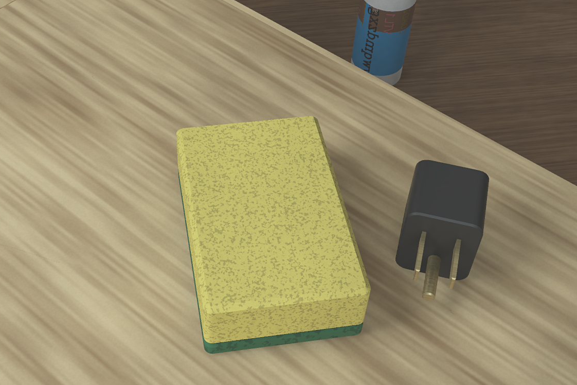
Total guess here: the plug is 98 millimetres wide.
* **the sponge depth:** 309 millimetres.
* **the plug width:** 28 millimetres.
